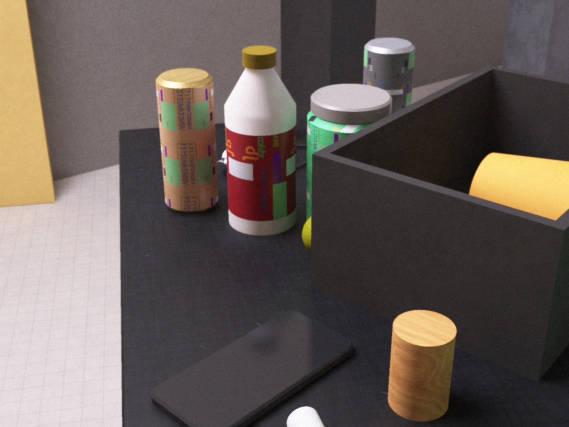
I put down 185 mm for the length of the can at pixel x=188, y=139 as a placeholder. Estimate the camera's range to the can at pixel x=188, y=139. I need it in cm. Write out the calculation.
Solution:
Real span ≈ 14.0 cm
Opposite edges: (183, 68), (190, 213)
Span in pixels = √((190 − 183)² + (213 − 68)²) = 145 px
Focal length ≈ 810 px
Distance = focal length × real span ÷ span in pixels = 810 × 14.0 ÷ 145 = 78.2 cm
